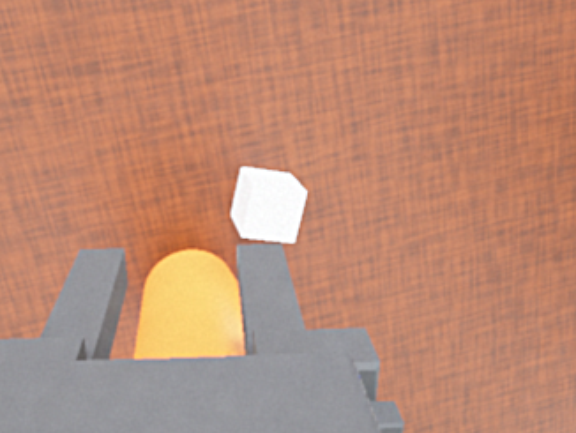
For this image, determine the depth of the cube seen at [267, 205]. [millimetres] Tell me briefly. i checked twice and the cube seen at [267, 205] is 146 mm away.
Depth: 146 mm.
